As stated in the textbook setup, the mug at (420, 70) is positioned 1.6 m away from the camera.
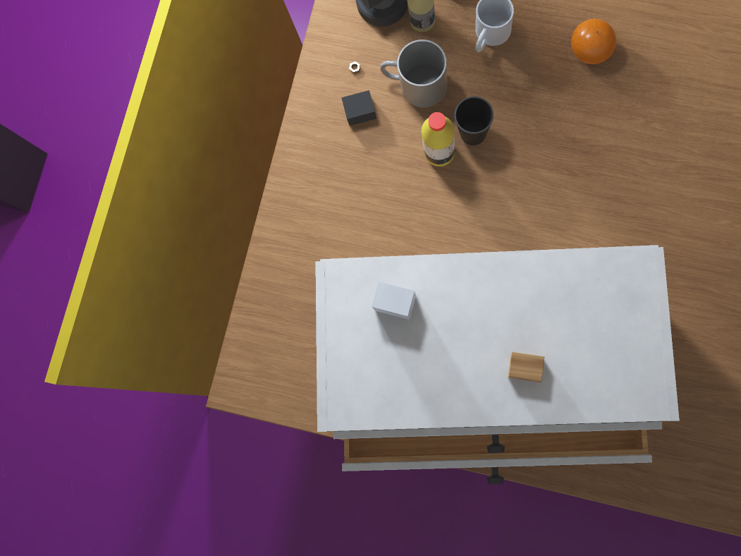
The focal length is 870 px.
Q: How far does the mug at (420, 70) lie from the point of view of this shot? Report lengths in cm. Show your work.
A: Depth = 160.0 cm (given)
No estimate is needed, so the answer is 160.0 cm.
